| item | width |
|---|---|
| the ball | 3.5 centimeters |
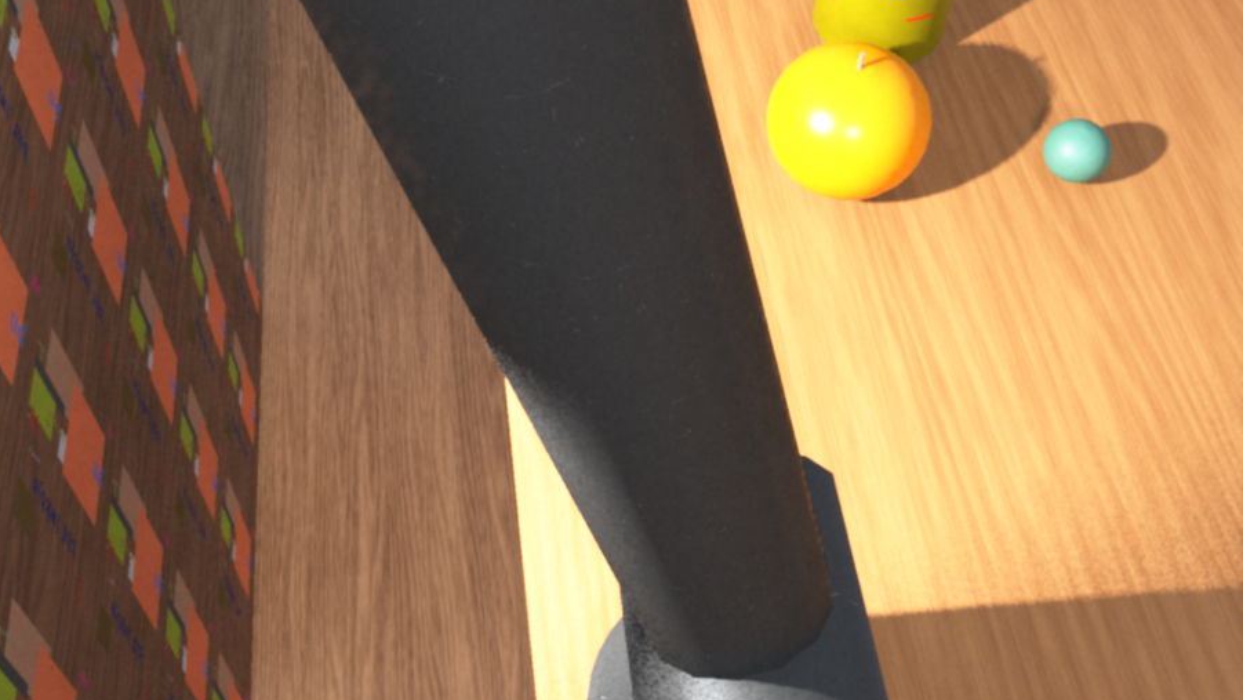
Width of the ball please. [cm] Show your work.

True size = 3.5 cm (your figure)
No estimate is needed, so the answer is 3.5 cm.
